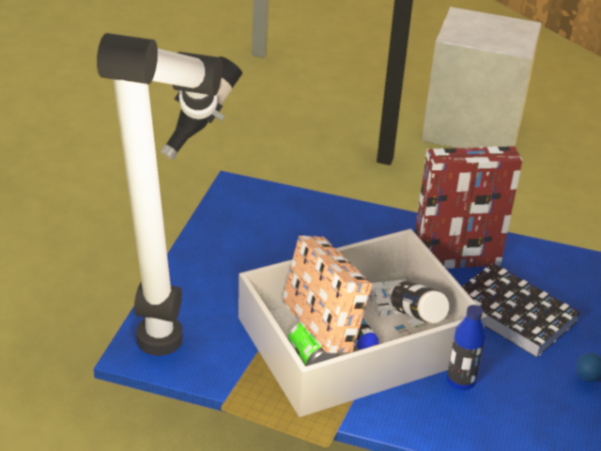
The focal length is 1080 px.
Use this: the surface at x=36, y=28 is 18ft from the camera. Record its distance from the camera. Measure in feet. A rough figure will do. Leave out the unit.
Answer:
18
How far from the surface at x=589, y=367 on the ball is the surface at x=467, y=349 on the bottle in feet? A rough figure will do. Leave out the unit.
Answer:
1
